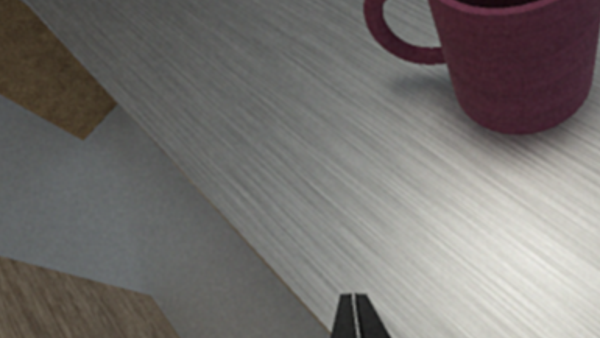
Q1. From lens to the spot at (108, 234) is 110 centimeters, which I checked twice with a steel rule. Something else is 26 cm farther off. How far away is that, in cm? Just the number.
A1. 136

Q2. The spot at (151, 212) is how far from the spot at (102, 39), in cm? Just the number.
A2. 72.1

